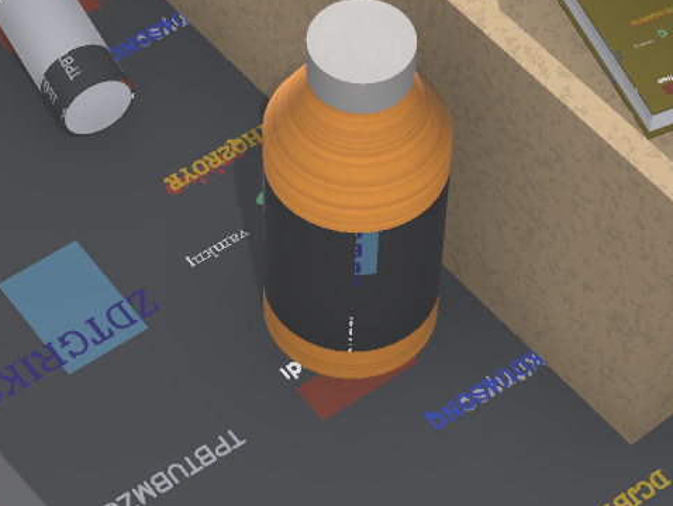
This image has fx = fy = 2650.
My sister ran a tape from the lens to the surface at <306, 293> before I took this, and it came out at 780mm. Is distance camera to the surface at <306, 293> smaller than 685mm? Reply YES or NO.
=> NO
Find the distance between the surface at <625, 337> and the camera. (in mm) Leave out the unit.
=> 765
